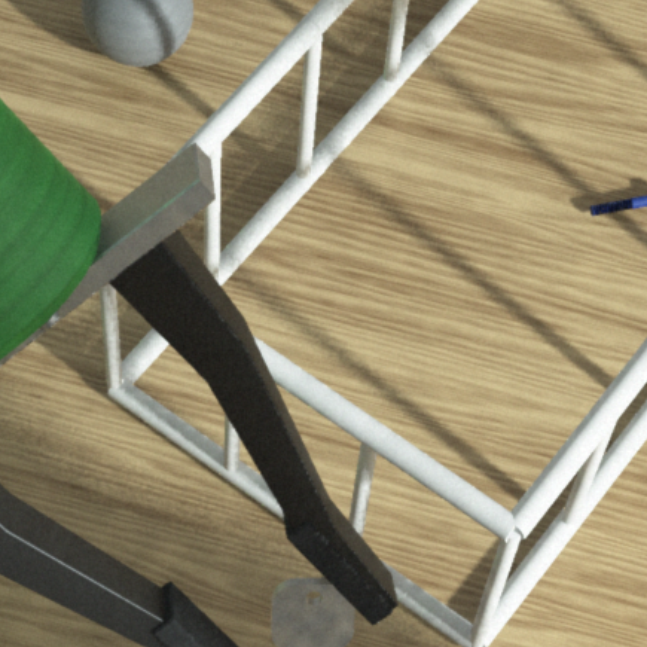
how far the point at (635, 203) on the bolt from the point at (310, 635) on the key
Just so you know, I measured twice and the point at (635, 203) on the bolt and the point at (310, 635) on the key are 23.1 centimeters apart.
23.1 centimeters

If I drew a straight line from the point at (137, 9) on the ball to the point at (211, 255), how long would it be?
7.5 centimeters

